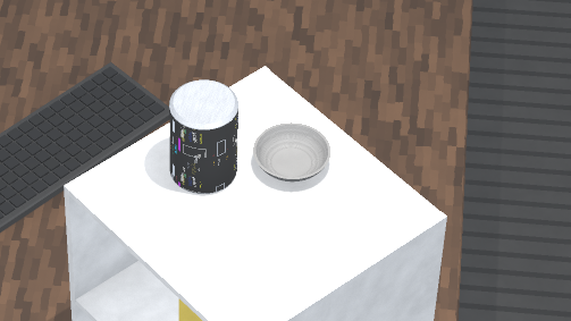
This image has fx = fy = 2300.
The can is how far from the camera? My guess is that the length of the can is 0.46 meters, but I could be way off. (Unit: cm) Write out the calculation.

Actual size ≈ 12.5 cm
Edges: (203, 79), (203, 193)
Size in pixels = 193 - 79 = 114 px
Distance from the camera = focal length * actual size / size in pixels = 2300 * 12.5 / 114 = 252.2 cm
